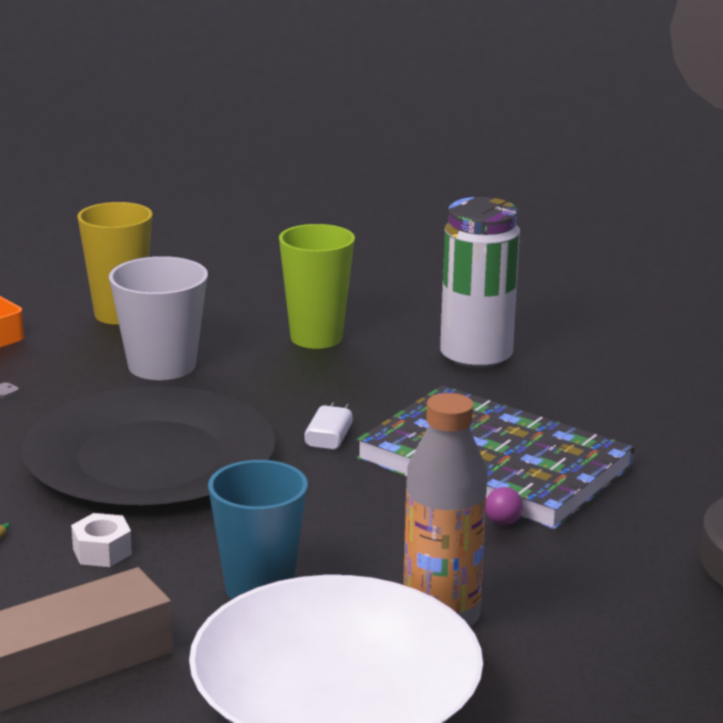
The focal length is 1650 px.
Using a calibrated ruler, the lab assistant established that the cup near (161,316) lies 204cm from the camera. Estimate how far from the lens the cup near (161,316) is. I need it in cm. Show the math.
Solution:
Depth ≈ 204.0 cm (from the question)
There's nothing to calculate: the depth is 204.0 cm.
